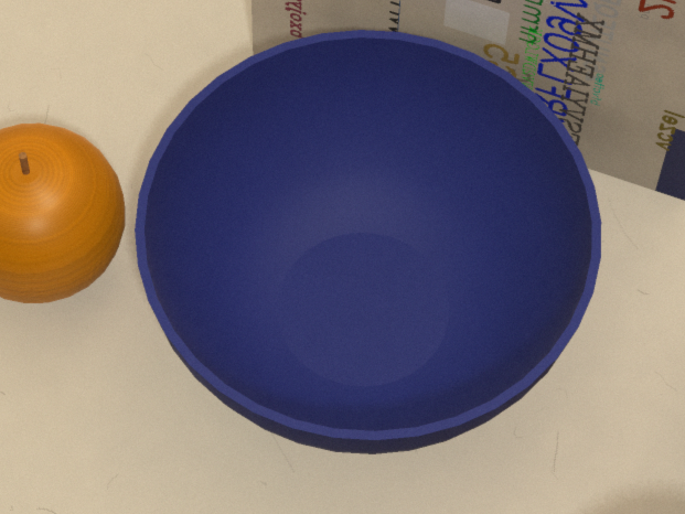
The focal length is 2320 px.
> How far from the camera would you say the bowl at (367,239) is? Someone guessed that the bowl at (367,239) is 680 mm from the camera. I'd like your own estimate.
Somewhere near 790 mm.
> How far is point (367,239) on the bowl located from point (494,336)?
Around 58 mm.
